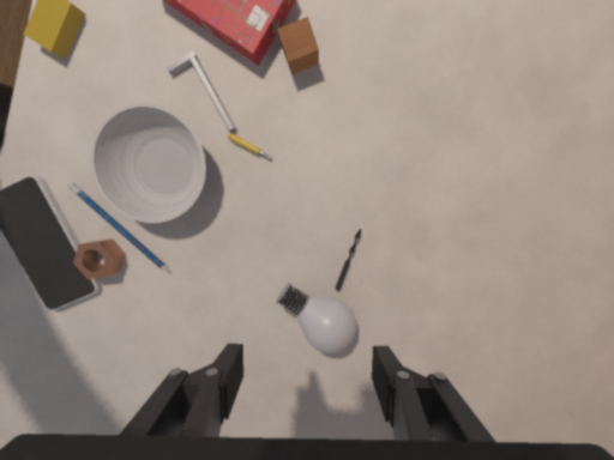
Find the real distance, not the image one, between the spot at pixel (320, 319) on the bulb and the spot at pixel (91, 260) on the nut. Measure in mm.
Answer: 261
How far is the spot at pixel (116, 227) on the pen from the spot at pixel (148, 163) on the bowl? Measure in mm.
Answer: 78
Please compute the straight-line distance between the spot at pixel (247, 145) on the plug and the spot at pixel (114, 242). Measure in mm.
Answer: 186
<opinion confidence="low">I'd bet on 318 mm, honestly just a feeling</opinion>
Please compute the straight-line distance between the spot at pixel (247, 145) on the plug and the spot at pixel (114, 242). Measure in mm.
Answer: 186
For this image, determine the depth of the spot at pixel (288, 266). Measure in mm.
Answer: 303
